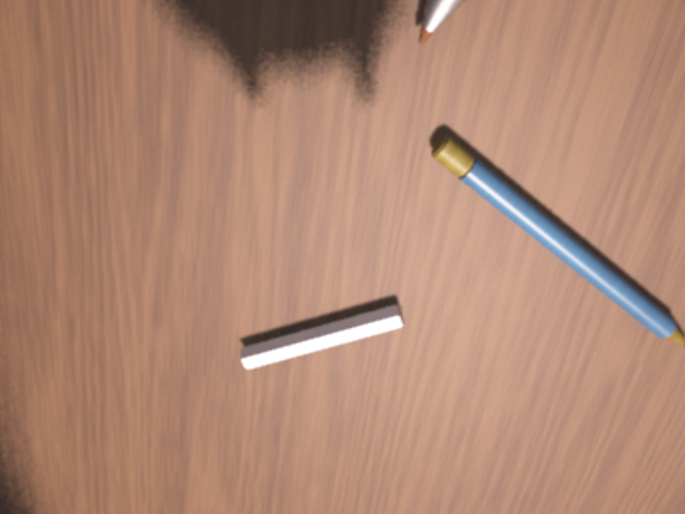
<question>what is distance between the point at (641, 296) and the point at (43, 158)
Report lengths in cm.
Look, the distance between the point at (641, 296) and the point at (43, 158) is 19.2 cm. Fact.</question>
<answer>19.2 cm</answer>
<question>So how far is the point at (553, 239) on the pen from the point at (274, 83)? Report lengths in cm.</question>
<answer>~9.5 cm</answer>
